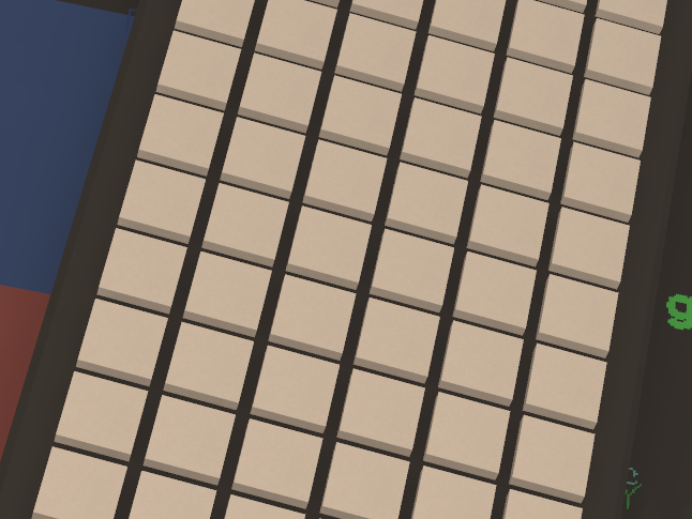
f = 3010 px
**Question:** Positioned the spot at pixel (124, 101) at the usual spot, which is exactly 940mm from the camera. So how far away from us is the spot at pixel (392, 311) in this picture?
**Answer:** about 911mm

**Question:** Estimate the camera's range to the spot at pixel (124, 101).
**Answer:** 940mm

